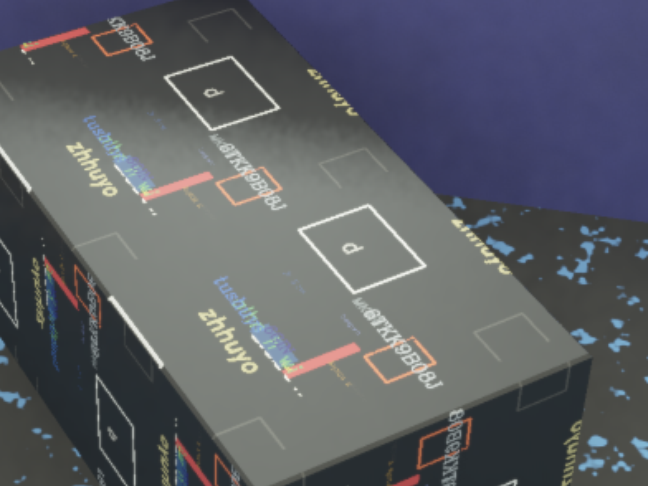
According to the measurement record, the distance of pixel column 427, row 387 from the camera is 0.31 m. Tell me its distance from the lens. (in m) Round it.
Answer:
The camera is 0.31 m from pixel column 427, row 387.
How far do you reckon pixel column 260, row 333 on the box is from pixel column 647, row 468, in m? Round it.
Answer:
Straight line: 0.09 m.
